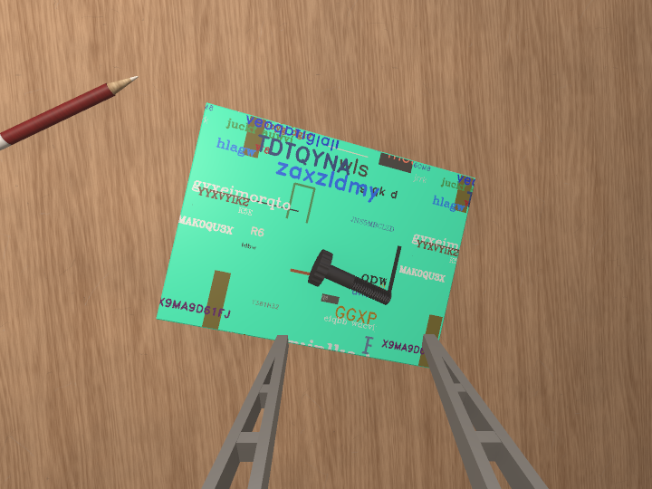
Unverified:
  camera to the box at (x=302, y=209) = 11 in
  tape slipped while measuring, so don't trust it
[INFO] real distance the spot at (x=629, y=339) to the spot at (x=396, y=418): 8.8 in
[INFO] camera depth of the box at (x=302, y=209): 8.8 in
